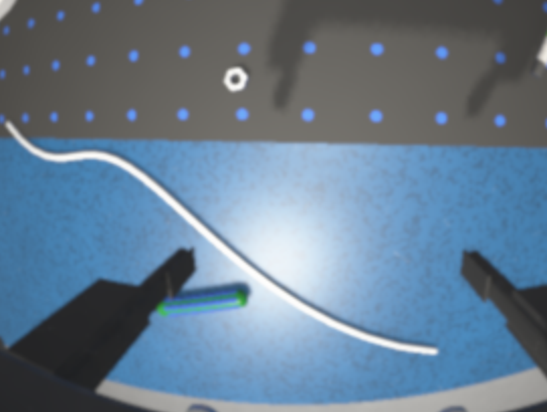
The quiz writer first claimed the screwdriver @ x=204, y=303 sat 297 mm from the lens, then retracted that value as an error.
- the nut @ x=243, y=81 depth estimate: 209 mm
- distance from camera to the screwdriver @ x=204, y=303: 249 mm
